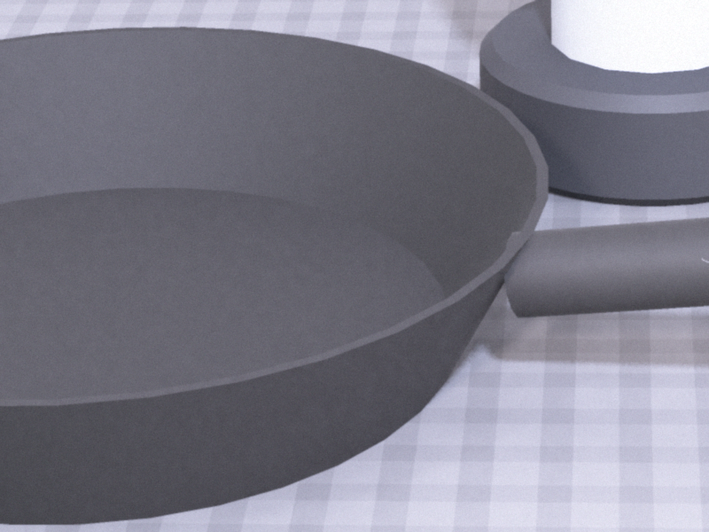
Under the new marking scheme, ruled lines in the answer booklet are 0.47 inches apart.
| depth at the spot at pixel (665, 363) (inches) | 28 |
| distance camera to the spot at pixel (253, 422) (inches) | 24.8 |
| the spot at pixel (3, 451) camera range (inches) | 24.6 |
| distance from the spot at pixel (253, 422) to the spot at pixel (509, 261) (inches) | 3.1 |
